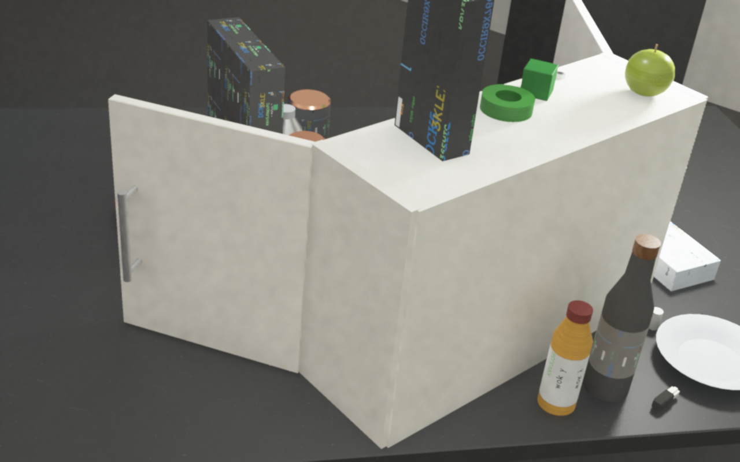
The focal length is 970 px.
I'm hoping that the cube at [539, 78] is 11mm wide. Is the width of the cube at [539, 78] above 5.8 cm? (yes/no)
no

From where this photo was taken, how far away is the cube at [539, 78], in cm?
120 cm

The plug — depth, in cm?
124.4 cm

